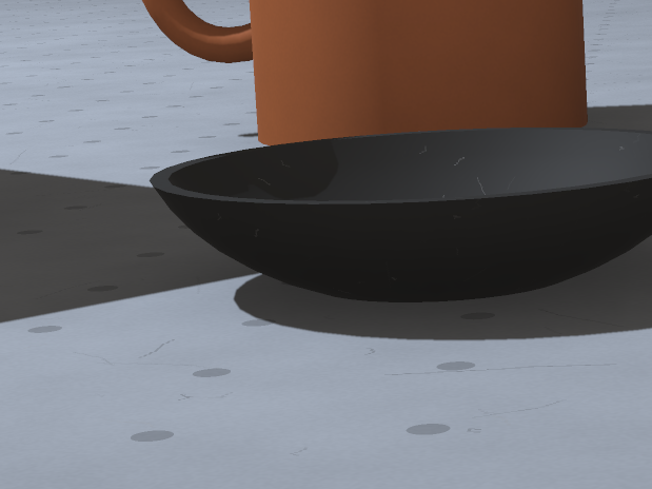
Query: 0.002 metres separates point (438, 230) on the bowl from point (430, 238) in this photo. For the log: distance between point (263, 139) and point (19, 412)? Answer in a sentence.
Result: It comes to 0.273 metres.
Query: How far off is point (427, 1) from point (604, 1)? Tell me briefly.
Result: 0.653 metres
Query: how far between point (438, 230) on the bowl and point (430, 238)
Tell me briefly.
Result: 0.002 metres, as you mentioned.
